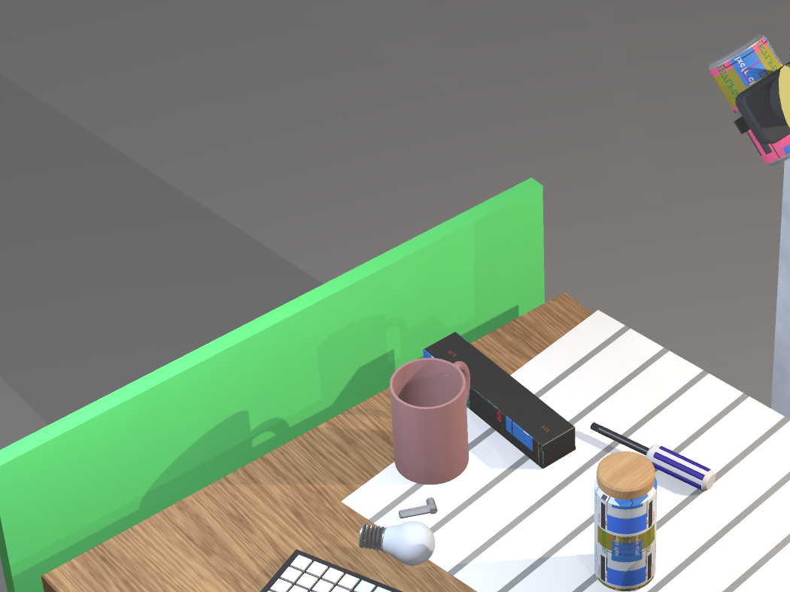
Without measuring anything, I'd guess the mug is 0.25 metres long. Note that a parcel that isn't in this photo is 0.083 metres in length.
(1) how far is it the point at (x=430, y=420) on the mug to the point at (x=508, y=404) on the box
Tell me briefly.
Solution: Around 0.13 metres, point to point.
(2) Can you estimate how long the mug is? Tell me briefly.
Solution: Around 0.13 metres, longest side.
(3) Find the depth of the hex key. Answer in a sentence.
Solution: The depth is 2.91 metres.
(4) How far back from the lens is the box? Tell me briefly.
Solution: Looks like 2.99 metres.
